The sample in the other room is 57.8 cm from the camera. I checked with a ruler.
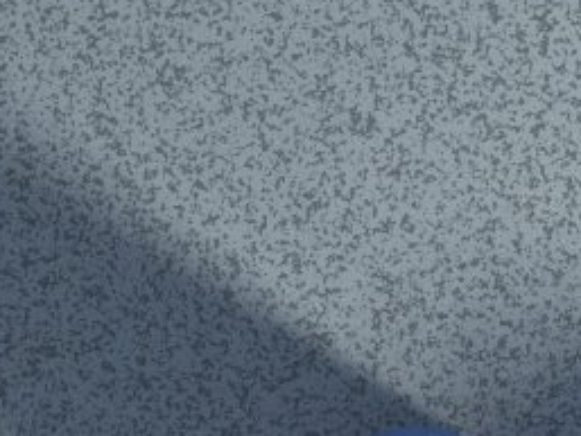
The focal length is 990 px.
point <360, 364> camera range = 26.3 cm
